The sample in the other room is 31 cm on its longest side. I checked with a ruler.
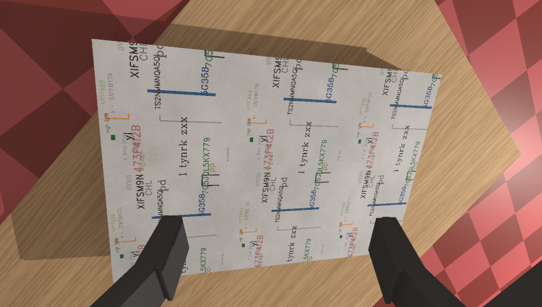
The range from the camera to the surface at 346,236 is 24 cm.
